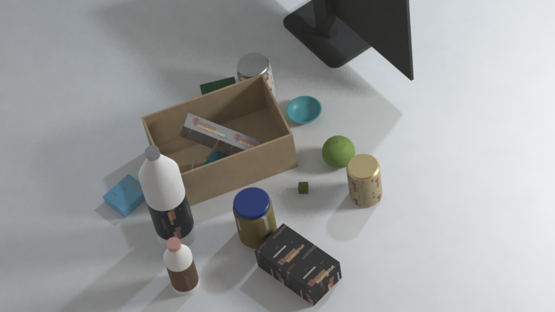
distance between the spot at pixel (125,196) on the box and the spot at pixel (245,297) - 0.39 m
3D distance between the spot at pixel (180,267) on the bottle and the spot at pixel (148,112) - 0.55 m
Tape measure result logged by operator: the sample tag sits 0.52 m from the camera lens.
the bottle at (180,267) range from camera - 3.01 m
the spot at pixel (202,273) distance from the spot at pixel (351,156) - 0.43 m
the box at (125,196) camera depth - 3.24 m
